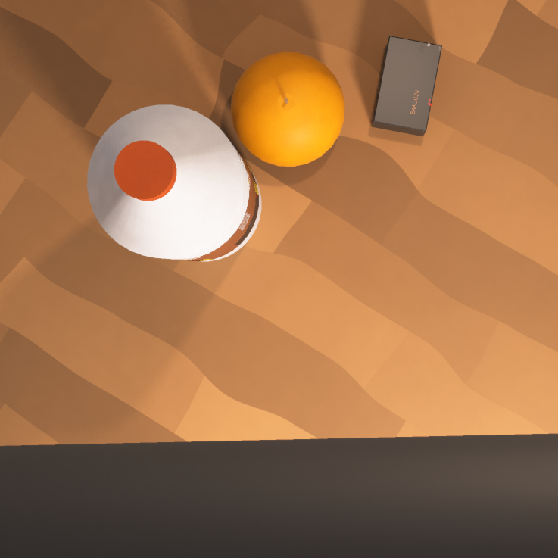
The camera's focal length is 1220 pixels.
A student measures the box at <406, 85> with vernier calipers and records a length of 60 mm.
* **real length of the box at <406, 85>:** 60 mm
